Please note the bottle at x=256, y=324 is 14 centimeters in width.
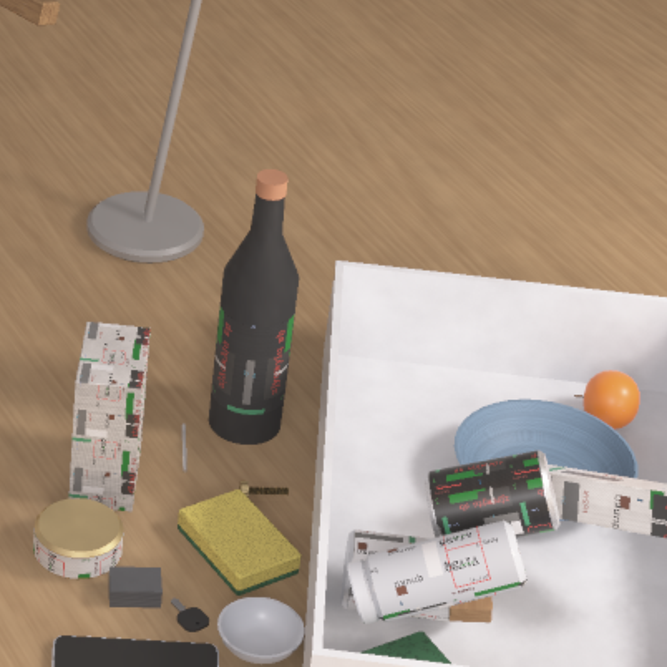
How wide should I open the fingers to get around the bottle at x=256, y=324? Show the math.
Real size = 14.0 cm (your figure)
So the width is 14.0 cm.
